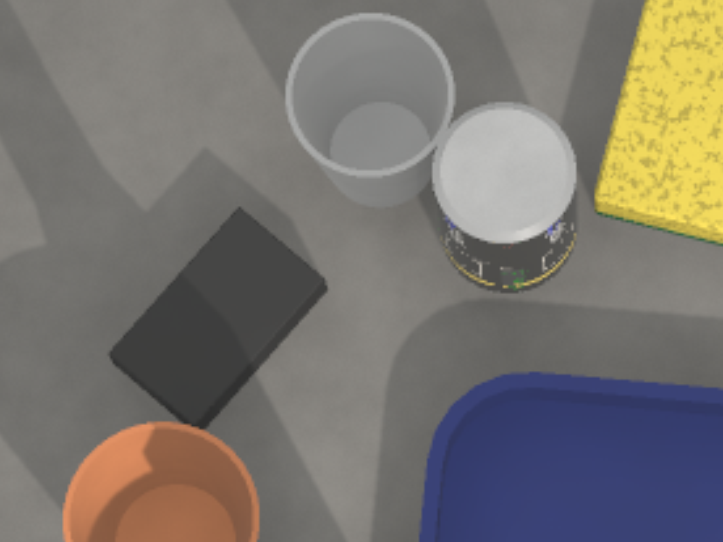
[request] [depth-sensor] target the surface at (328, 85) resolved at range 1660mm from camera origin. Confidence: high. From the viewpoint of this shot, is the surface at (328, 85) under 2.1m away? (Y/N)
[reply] Y
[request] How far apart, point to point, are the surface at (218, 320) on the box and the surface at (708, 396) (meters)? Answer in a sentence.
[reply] The 3D distance between the surface at (218, 320) on the box and the surface at (708, 396) comes to 0.17m.
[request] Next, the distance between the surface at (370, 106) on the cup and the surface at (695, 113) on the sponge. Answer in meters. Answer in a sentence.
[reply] Going straight from the surface at (370, 106) on the cup to the surface at (695, 113) on the sponge covers 0.12m.
